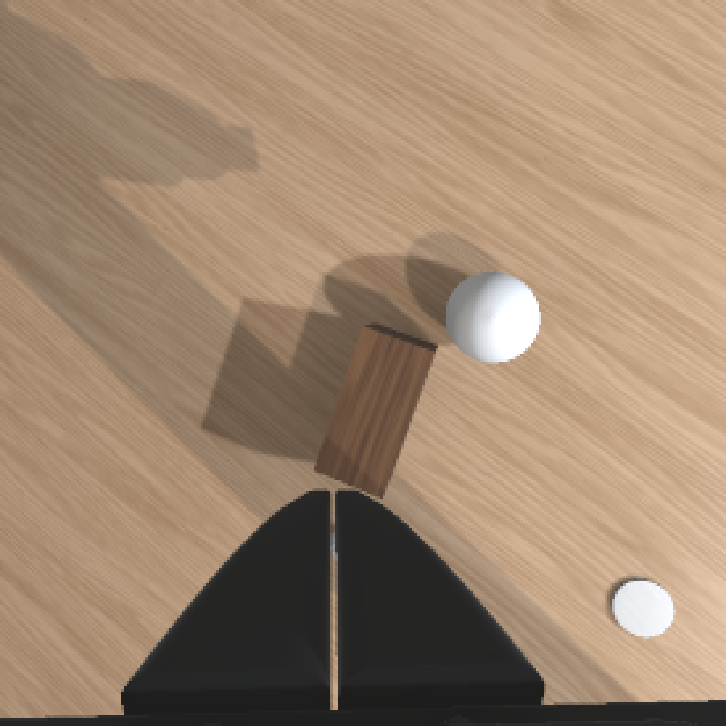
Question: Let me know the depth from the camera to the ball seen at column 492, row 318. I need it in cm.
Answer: approximately 24.3 centimetres

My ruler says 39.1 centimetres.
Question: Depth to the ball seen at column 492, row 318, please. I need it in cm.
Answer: 39.1 centimetres

